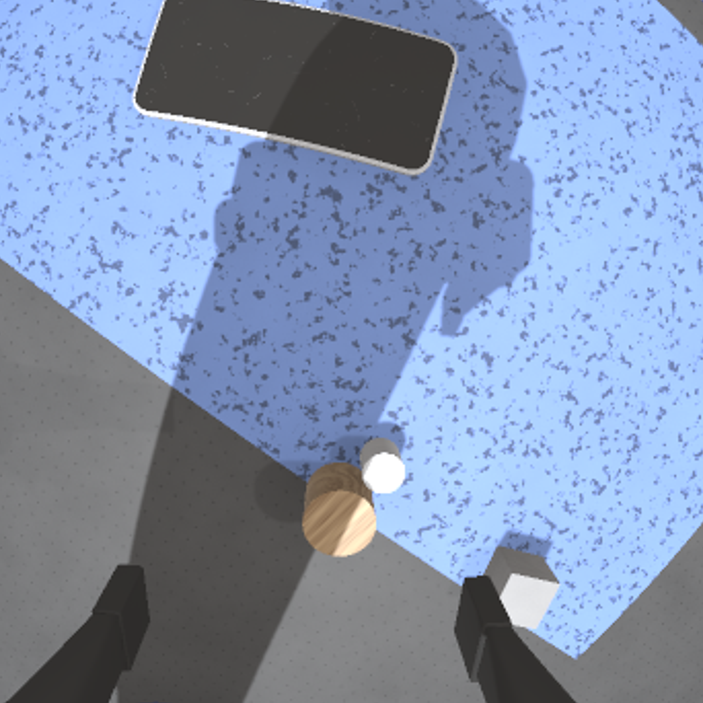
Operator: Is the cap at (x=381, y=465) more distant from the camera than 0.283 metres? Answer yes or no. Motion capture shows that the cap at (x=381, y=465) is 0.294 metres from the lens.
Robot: Yes
